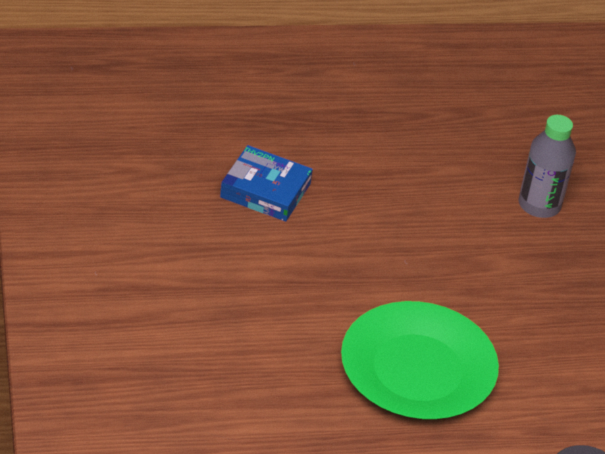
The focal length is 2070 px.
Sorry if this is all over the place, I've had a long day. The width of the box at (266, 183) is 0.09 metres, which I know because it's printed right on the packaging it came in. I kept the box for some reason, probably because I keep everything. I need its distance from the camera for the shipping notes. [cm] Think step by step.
Real size ≈ 9.0 cm, as given
Edge pixels: (230, 169), (302, 196)
Size in the image = √((302 - 230)² + (196 - 169)²) = 77 px
Distance from the camera = focal length × real size / size in the image = 2070 × 9.0 / 77 = 241.9 cm
